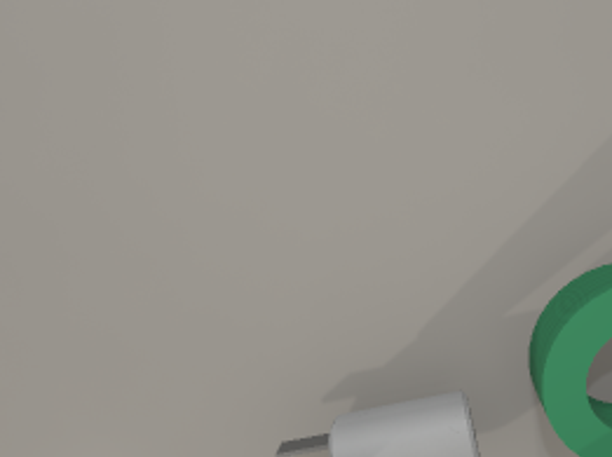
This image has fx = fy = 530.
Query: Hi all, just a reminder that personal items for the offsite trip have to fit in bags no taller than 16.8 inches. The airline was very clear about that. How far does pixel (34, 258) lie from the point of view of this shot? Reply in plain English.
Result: The depth of pixel (34, 258) is 6.5 inches.
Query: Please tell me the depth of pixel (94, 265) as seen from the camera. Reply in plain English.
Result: Relative to the camera, pixel (94, 265) sits at a depth of 6.4 inches.
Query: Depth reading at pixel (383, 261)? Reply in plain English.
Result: Pixel (383, 261) sits 5.6 inches from the camera.
